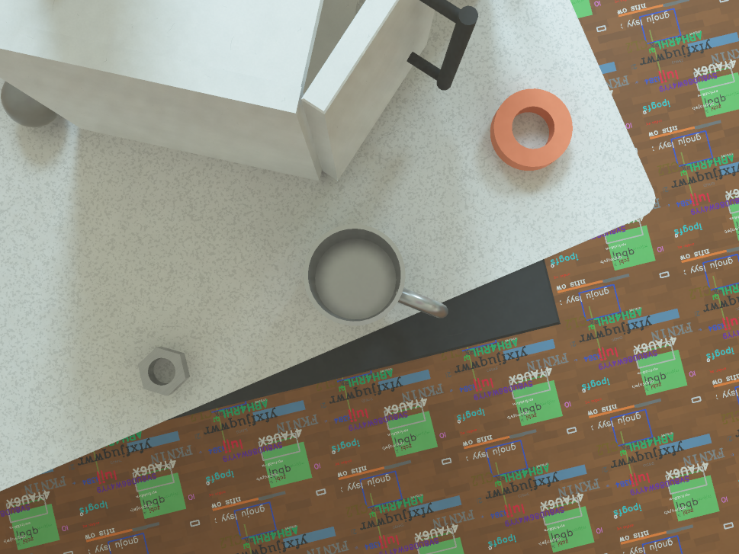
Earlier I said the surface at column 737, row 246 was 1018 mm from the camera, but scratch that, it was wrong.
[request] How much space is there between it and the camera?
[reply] 1354 mm
